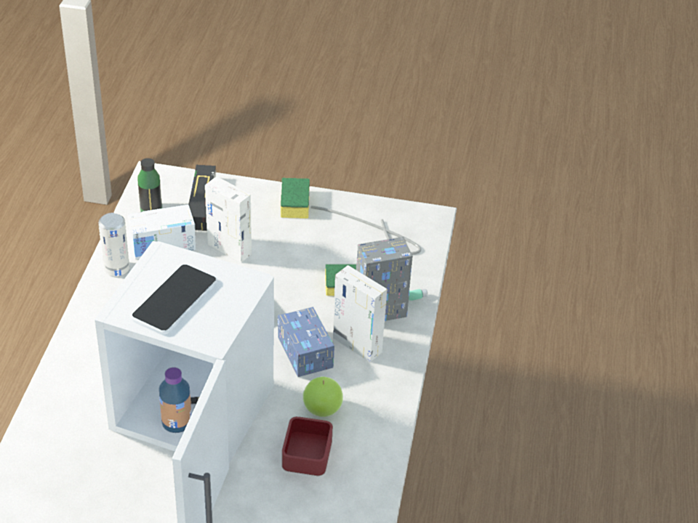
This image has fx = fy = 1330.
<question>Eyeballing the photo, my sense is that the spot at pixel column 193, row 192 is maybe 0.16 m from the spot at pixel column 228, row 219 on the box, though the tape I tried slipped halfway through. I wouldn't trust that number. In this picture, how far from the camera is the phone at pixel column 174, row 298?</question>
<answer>About 2.28 m</answer>
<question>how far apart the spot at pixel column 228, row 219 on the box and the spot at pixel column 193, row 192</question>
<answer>About 0.19 m</answer>
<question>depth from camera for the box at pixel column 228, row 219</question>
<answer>About 2.72 m</answer>
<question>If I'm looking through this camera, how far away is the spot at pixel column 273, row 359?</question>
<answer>About 2.47 m</answer>
